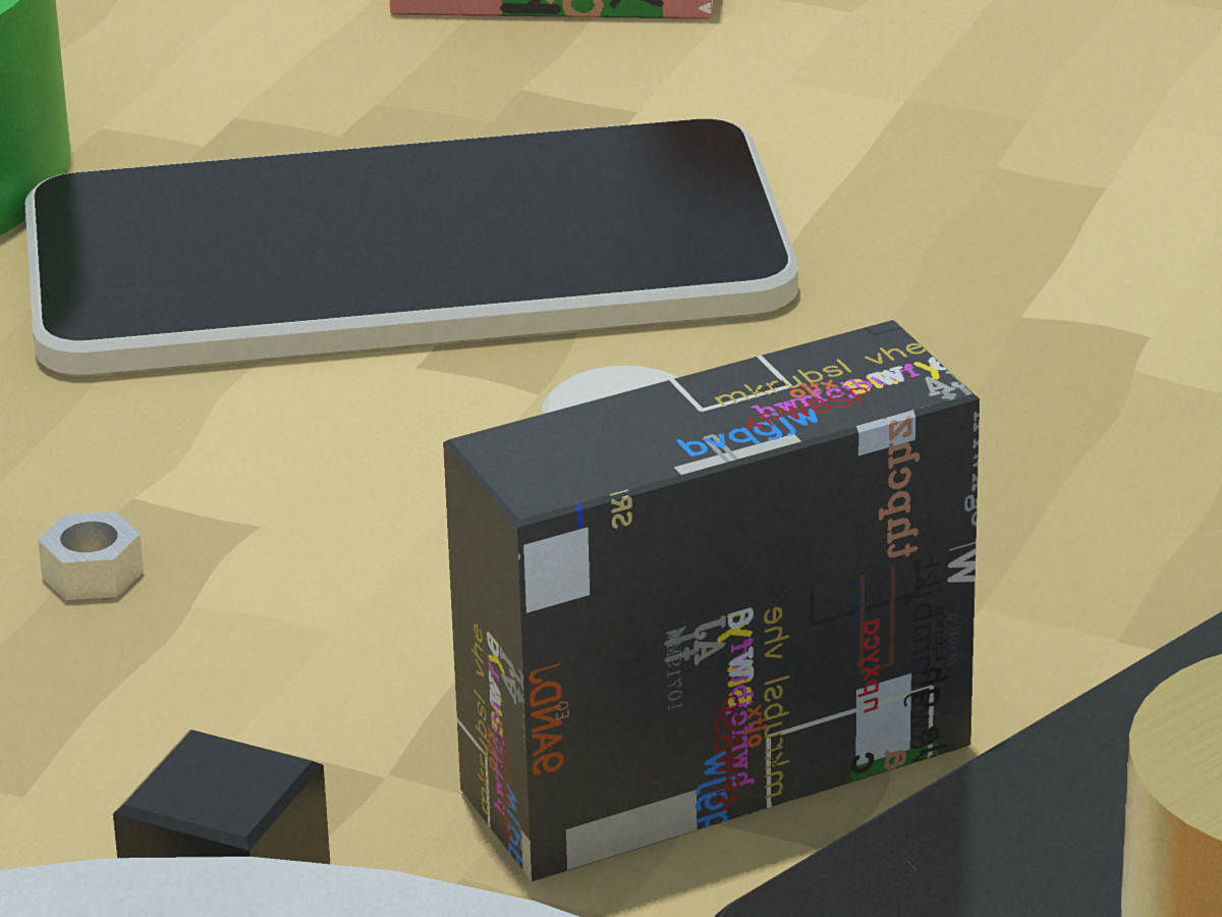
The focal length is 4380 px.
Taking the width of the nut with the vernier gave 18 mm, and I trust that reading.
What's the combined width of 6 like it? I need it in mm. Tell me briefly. It works out to 108 mm.
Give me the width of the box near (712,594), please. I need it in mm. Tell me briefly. Width-wise, the box near (712,594) comes in at 87 mm.
